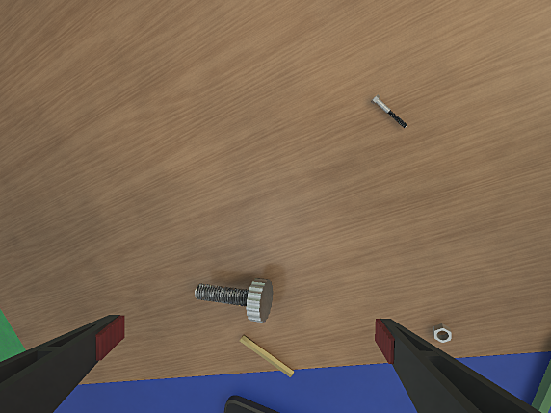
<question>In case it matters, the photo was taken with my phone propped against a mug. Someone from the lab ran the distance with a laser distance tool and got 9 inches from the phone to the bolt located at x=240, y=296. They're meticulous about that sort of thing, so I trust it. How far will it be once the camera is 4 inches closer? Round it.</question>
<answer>5 inches</answer>
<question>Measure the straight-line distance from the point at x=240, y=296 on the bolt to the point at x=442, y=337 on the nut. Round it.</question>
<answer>around 5 inches</answer>
